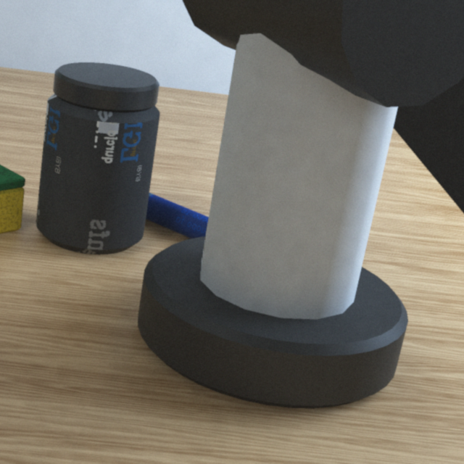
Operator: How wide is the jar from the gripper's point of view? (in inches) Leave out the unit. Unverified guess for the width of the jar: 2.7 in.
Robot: 2.6
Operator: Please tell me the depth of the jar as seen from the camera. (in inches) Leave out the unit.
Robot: 23.7
